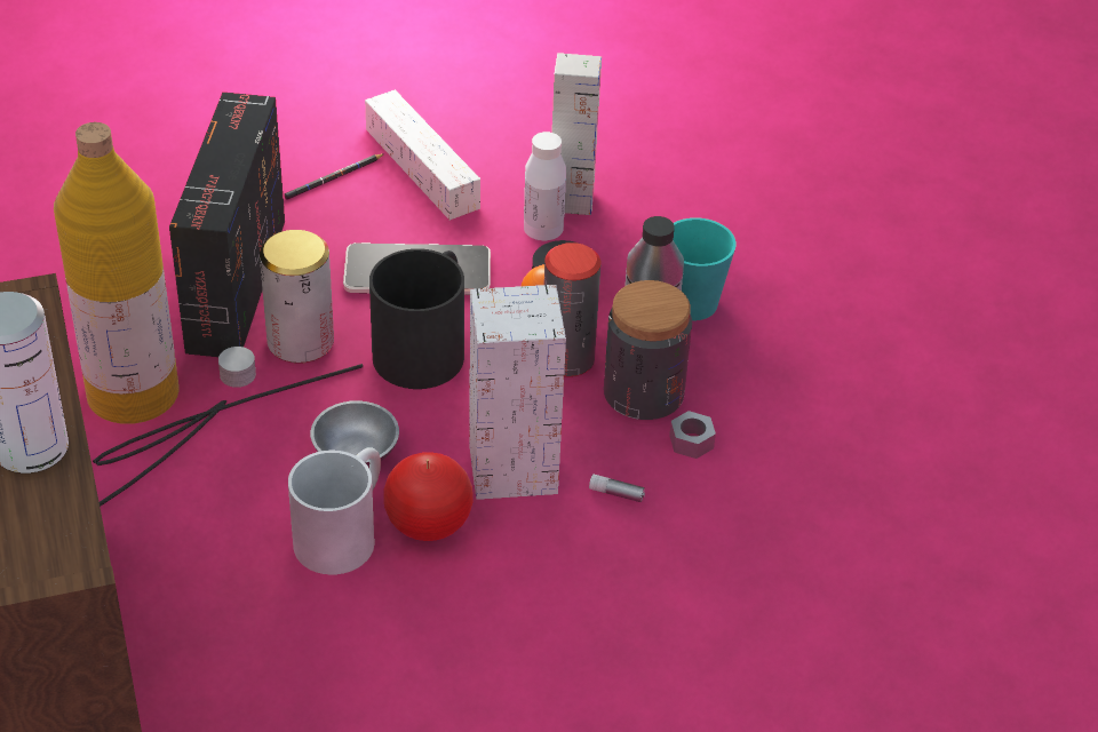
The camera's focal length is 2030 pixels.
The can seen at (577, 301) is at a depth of 1.91 m.
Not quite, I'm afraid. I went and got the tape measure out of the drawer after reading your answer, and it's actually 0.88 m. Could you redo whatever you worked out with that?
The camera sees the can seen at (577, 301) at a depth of 0.88 m.
